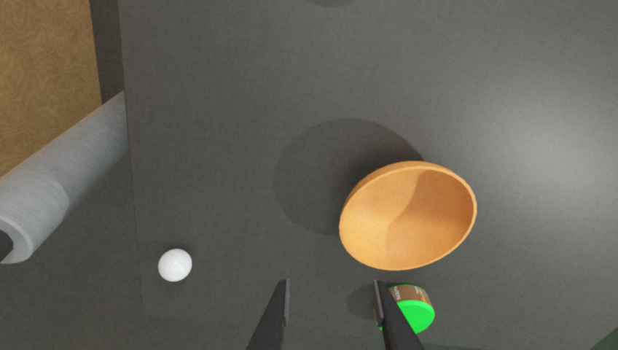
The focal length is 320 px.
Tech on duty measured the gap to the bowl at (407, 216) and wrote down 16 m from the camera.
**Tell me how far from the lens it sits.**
That 16 m doesn't fit this picture. I'd estimate 15.8 in.

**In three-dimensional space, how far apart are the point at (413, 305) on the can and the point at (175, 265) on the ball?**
about 12.8 in

